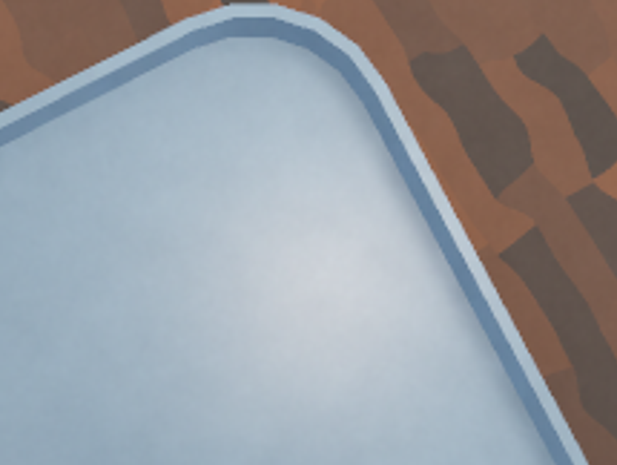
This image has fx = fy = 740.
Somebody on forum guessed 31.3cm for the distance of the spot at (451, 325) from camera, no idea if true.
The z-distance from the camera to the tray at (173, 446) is 26.4cm.
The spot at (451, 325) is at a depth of 28.9cm.
